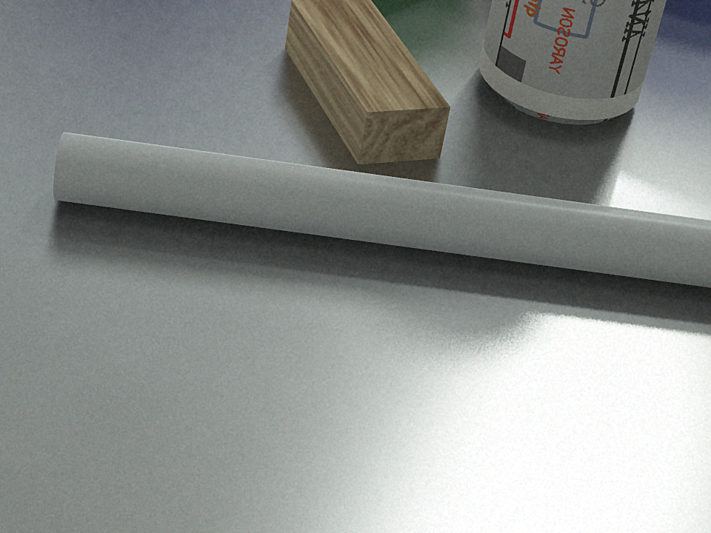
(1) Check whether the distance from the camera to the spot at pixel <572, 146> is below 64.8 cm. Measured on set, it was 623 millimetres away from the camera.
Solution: yes
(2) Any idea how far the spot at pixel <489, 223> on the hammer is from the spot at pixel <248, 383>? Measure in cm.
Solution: 10.4 cm
